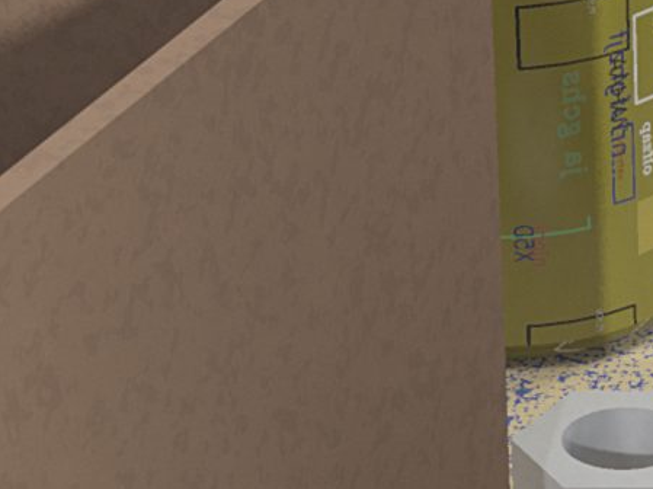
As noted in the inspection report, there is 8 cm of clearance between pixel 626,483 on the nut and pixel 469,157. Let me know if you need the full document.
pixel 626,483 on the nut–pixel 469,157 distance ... 8 cm
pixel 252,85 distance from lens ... 61.8 cm
